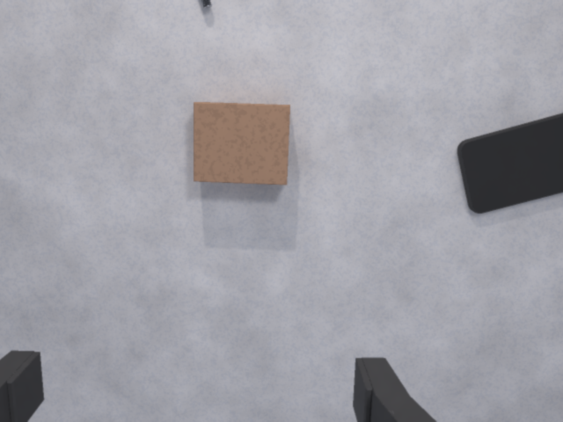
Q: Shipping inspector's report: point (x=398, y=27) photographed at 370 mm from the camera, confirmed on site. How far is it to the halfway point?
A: 185 mm
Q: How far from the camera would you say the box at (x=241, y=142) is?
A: 360 mm
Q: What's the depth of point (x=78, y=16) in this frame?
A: 369 mm
